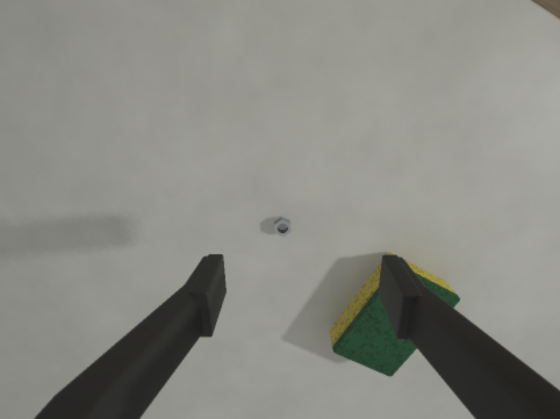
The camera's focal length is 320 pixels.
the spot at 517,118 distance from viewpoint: 22.5 centimeters.
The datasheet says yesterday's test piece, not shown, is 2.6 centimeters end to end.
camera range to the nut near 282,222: 24.7 centimeters.
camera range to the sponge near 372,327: 25.9 centimeters.
